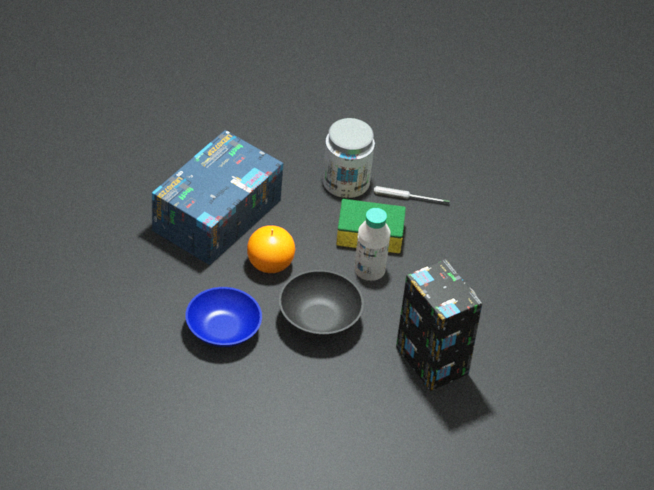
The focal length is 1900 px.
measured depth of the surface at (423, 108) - 3.13 m
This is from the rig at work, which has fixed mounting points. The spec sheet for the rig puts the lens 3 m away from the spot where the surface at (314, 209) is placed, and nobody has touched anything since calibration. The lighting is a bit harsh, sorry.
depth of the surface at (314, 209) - 3 m
